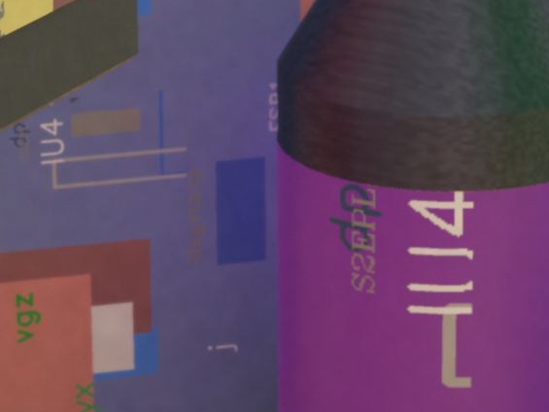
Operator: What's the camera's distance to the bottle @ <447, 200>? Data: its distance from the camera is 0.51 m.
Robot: 0.51 m
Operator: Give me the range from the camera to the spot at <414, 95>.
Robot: 0.507 m
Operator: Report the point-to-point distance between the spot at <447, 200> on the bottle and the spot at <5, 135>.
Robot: 0.089 m
